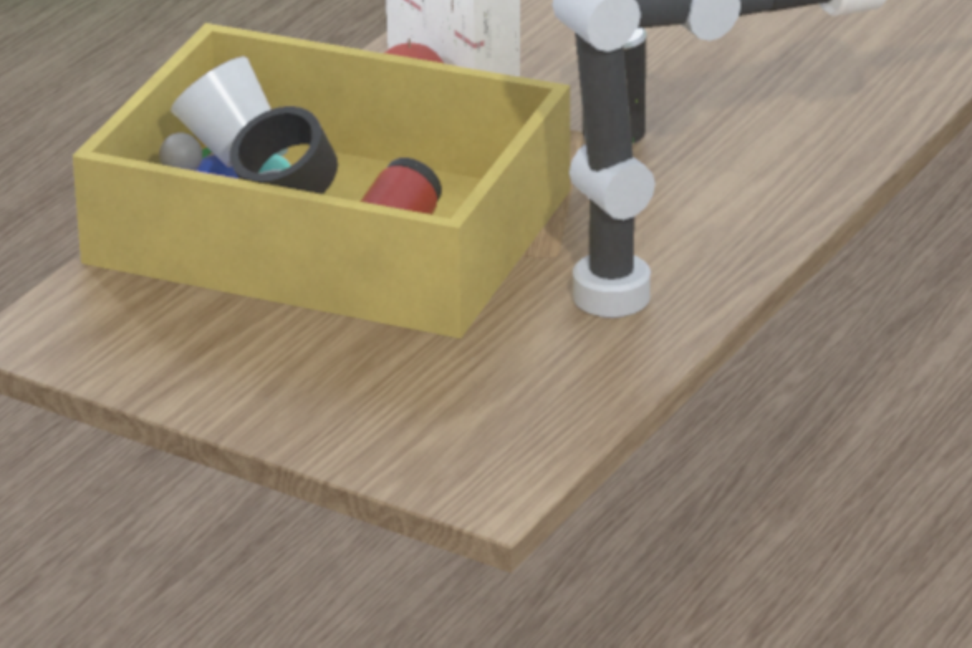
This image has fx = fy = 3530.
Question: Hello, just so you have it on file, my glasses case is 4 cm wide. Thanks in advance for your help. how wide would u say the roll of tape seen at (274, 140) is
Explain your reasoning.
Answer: Distance ≈ 337.1 cm
Edge pixels: (235, 137), (335, 155)
Span in pixels = √((335 - 235)² + (155 - 137)²) = 102 px
True span = distance × span in pixels / focal length = 337.1 × 102 / 3530 = 9.7 cm
